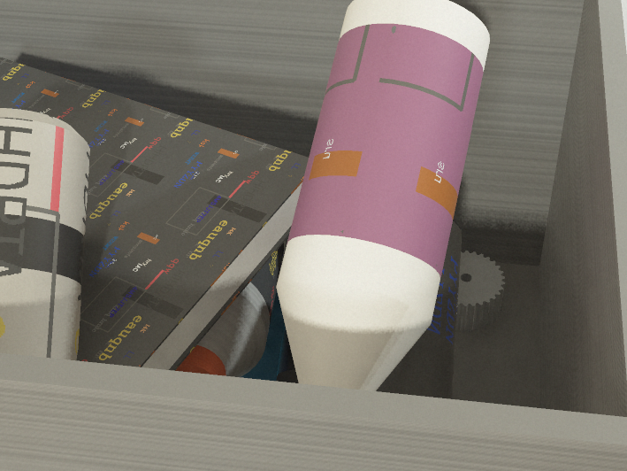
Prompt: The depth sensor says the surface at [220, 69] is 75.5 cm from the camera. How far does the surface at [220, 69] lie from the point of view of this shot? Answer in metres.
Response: 0.755 metres.

